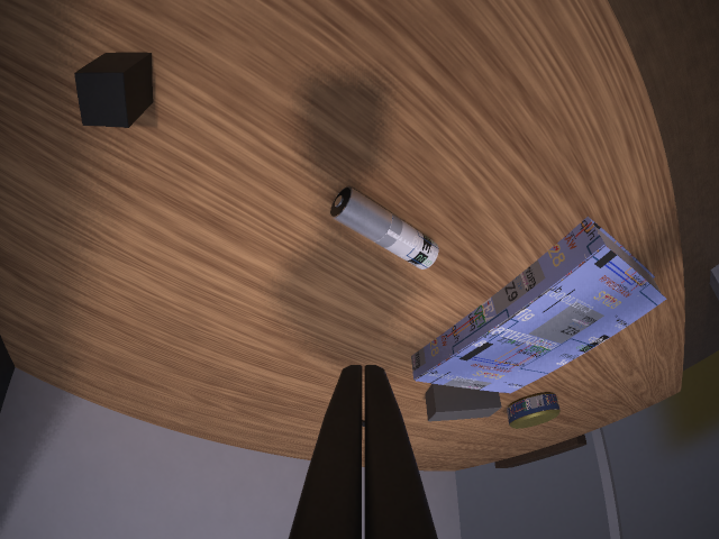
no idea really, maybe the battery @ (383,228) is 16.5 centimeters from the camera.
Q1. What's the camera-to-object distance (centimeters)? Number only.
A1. 18

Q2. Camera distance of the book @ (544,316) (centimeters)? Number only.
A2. 23.6

